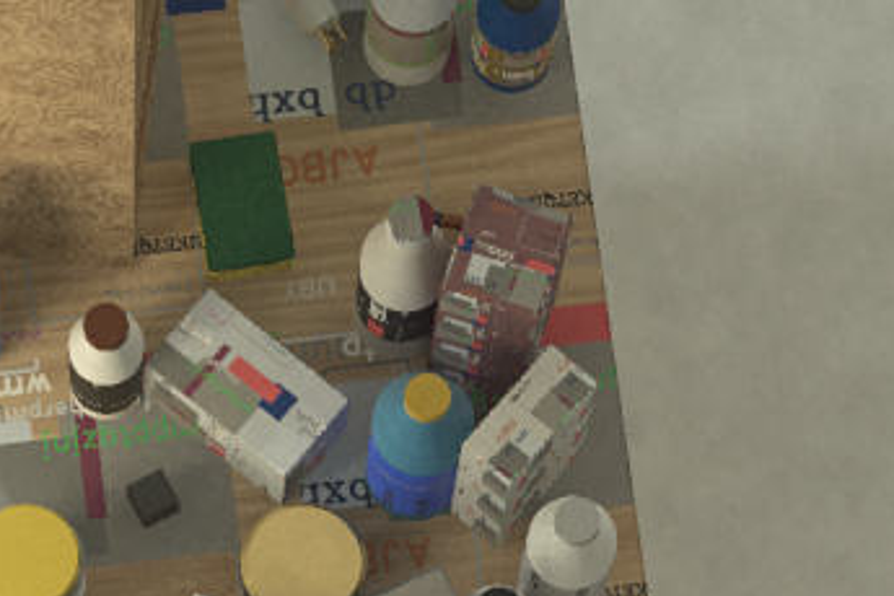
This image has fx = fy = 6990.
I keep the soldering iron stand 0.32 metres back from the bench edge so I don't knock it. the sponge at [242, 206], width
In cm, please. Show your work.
Distance ≈ 474.1 cm
Edges: (197, 213), (284, 199)
Size in pixels = √((284 - 197)² + (213 - 199)²) = 88 px
Real size = distance × size in pixels / focal length = 474.1 × 88 / 6990 = 6.0 cm
